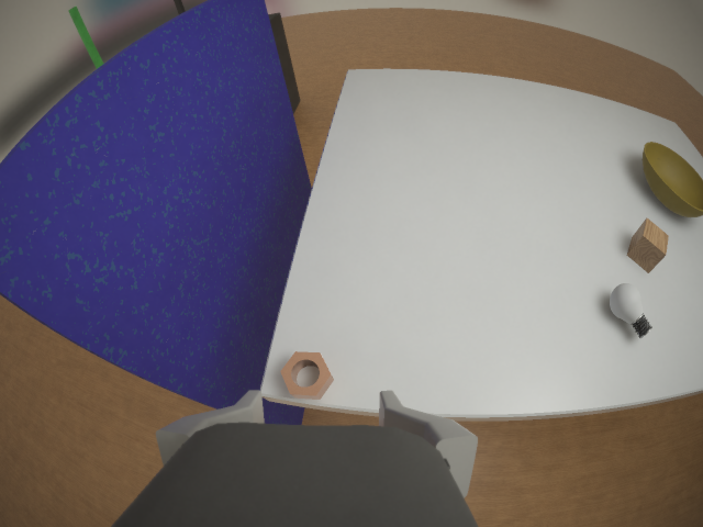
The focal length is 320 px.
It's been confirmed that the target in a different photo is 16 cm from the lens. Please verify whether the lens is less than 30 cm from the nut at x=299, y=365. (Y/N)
Y

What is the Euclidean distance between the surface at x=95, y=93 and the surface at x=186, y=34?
15 cm

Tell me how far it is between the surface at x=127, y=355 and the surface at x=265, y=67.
49 cm

